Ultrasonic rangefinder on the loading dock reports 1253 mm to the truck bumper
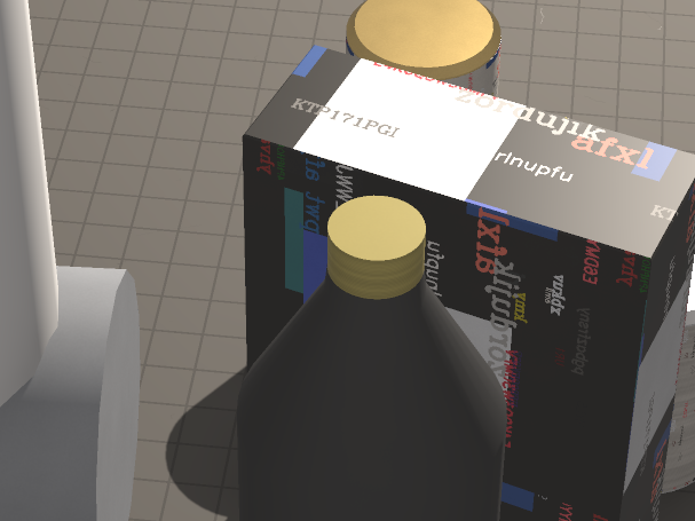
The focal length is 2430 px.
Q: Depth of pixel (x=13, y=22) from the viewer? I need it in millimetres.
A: Depth: 695 mm.
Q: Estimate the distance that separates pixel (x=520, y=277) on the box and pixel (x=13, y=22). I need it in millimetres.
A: I'd say 283 mm.
